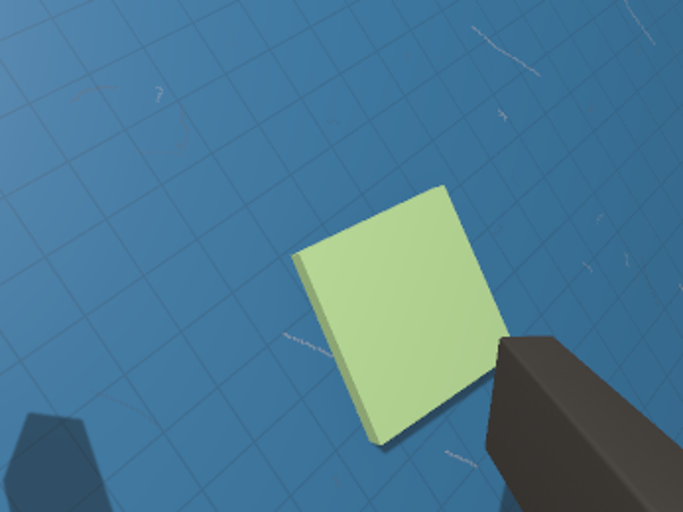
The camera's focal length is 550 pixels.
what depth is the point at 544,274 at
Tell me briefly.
Its depth is about 19.8 cm.
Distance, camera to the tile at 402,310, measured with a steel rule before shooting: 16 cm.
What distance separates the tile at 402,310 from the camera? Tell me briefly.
It's 16 cm away.
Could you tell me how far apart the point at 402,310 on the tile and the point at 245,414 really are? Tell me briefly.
Straight line: 5.2 cm.
